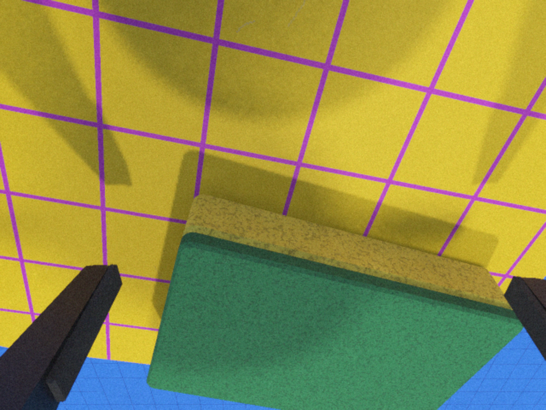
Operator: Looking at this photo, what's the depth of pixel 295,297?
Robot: 10.8 centimeters
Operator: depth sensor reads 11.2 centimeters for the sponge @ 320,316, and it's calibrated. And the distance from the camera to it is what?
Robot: 11.2 centimeters
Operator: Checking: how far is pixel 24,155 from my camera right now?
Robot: 11.1 centimeters
